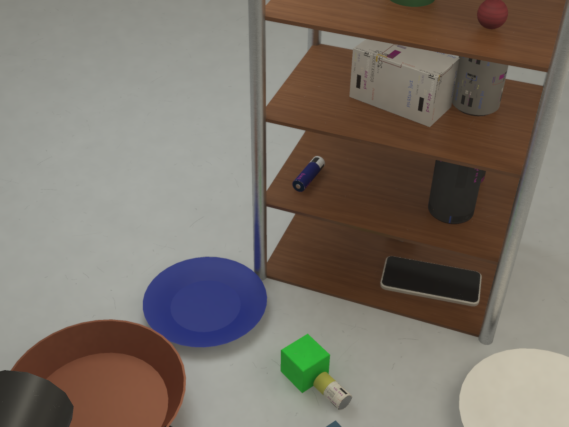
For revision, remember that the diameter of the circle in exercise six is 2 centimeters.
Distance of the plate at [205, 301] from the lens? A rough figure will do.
The camera sees the plate at [205, 301] at a depth of 119 centimeters.

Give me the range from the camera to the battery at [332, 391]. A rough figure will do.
The distance from the camera to the battery at [332, 391] is 104 centimeters.

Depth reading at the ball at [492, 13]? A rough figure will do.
Relative to the camera, the ball at [492, 13] sits at a depth of 90 centimeters.

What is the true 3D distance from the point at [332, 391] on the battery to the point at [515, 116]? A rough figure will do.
The straight-line distance between the point at [332, 391] on the battery and the point at [515, 116] is 45 centimeters.

